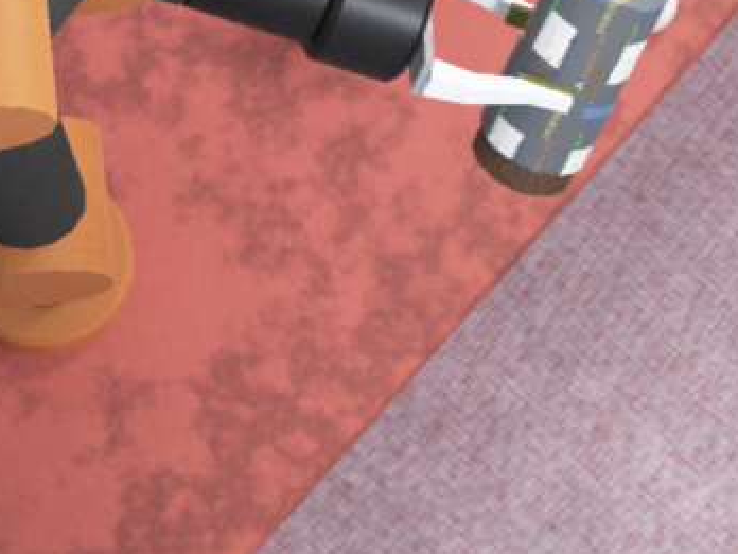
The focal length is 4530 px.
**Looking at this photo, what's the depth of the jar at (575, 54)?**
2.52 meters

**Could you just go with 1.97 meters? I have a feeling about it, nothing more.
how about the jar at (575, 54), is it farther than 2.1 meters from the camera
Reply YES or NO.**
YES

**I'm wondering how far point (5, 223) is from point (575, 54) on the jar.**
0.36 meters

